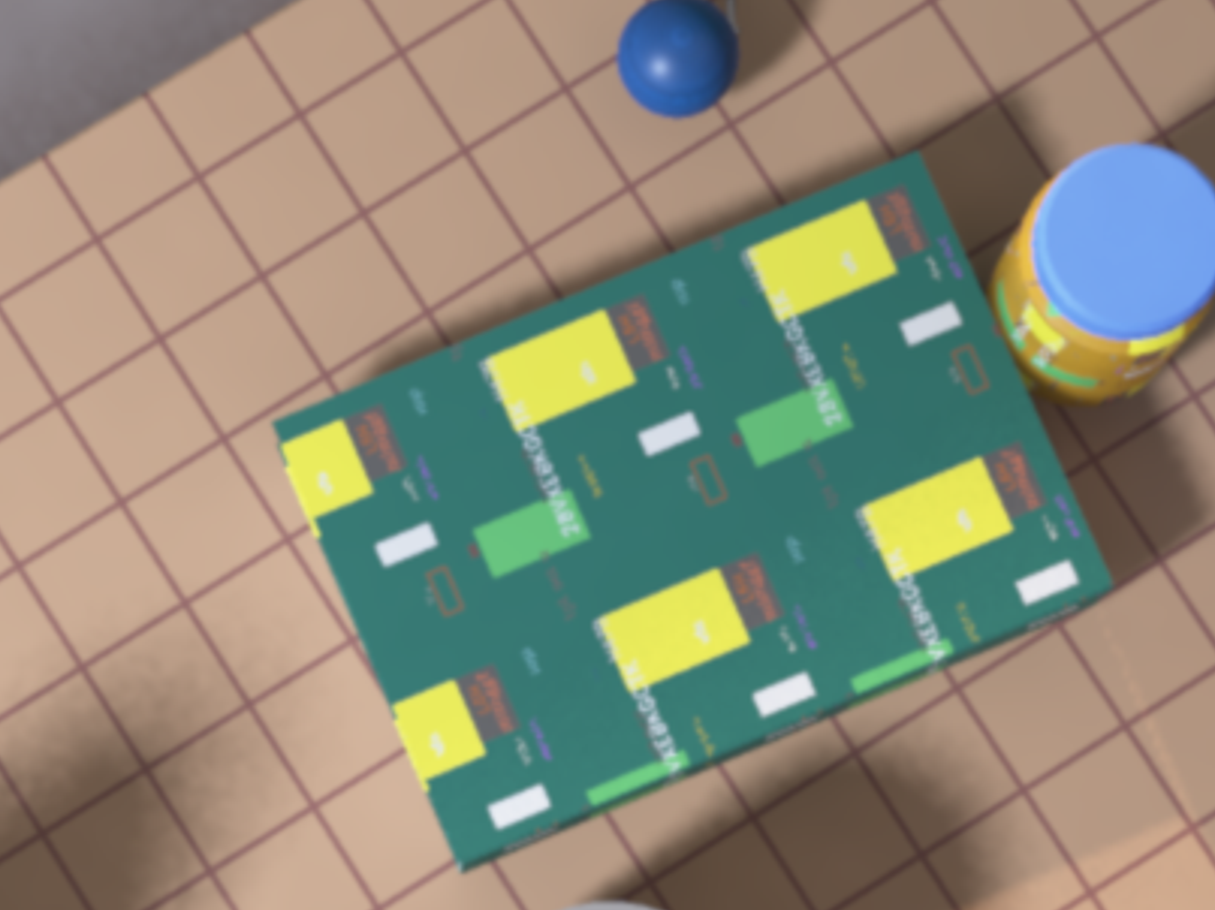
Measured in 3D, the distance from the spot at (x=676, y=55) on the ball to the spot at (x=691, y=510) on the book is 14.7 cm.
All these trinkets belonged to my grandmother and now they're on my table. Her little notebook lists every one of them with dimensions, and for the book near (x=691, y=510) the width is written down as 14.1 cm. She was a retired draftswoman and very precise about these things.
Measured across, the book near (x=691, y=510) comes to 14.1 cm.
